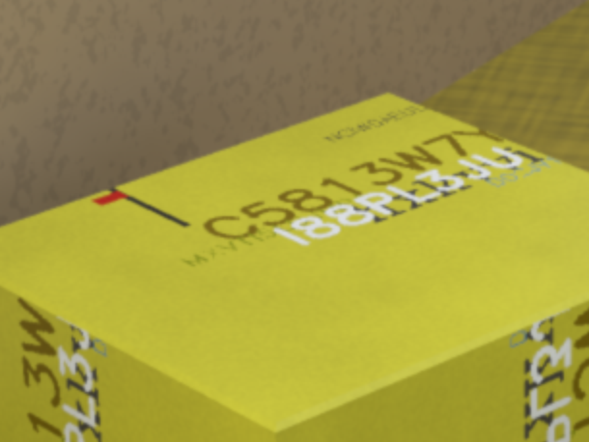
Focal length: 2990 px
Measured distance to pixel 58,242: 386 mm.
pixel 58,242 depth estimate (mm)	386
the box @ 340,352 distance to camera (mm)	354
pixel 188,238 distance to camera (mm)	386
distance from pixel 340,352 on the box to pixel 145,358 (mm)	23
